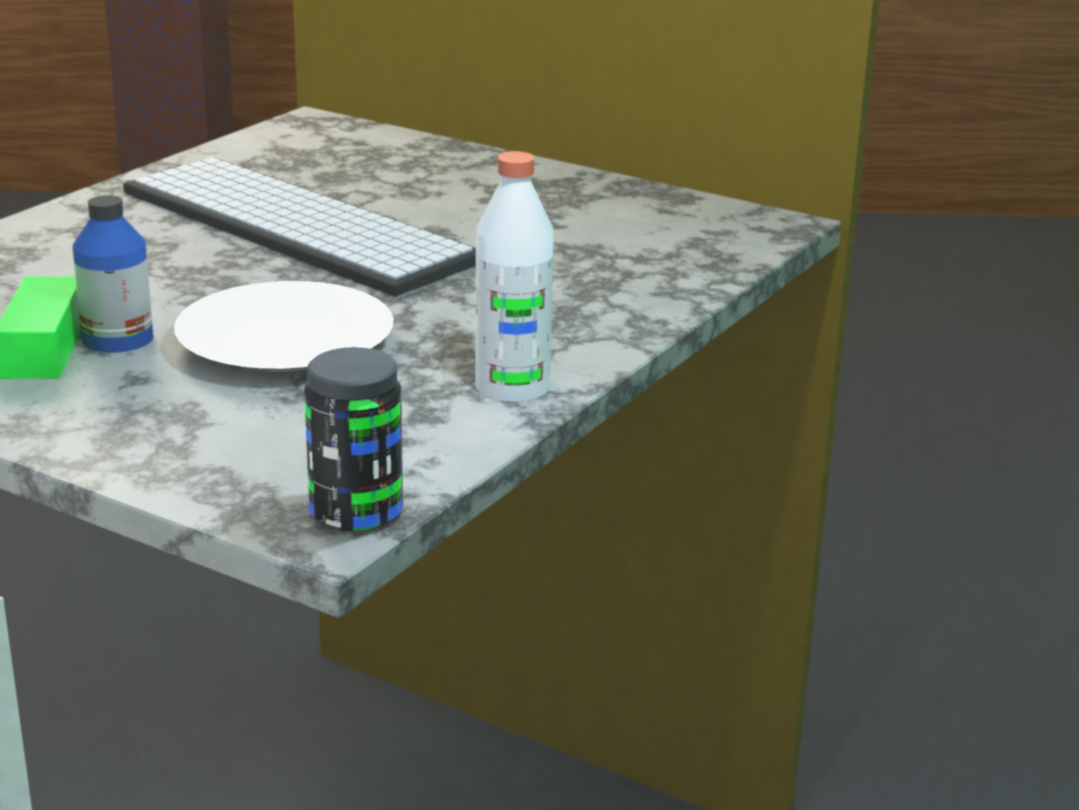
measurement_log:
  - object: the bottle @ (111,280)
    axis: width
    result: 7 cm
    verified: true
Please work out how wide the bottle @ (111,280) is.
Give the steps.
Physical size ≈ 7.0 cm (as stated)
No estimate is needed, so the answer is 7.0 cm.
